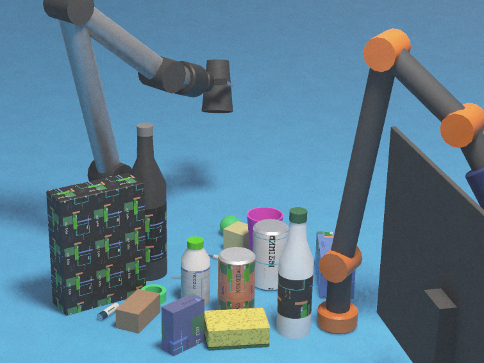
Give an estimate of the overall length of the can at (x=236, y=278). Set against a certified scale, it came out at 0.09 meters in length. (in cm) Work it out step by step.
Physical span = 9.0 cm (from the question)
Answer: 9.0 cm
